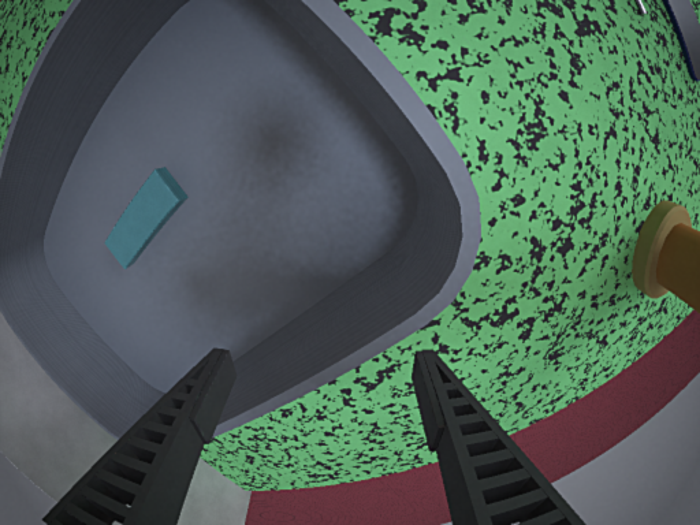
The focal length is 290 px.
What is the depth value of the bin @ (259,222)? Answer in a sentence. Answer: It's roughly 0.156 metres from the lens.
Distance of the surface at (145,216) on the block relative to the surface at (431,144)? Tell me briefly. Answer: roughly 0.155 metres
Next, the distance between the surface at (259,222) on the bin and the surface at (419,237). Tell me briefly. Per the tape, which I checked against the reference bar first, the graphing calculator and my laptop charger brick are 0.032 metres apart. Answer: Estimated: 0.086 metres.
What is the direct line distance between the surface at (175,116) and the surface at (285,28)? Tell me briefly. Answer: 0.077 metres
